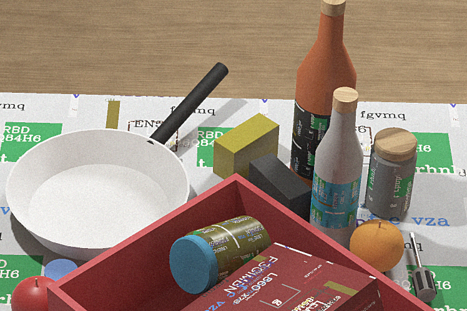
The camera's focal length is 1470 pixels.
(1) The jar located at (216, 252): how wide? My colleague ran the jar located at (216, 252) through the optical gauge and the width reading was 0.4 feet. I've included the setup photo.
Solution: 0.4 feet
